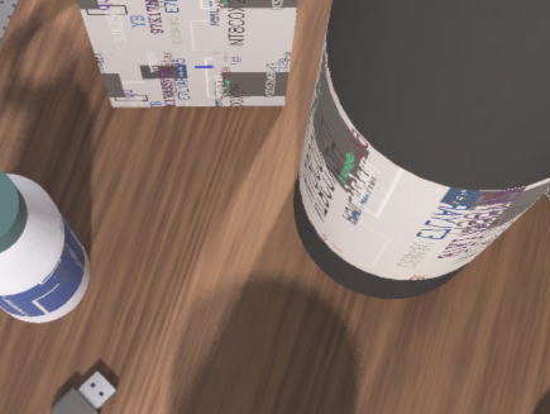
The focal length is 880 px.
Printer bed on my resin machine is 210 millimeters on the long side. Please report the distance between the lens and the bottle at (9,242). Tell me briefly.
The depth is 302 millimeters.
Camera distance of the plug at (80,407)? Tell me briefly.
Close to 369 millimeters.
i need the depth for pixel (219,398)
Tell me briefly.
Approximately 382 millimeters.
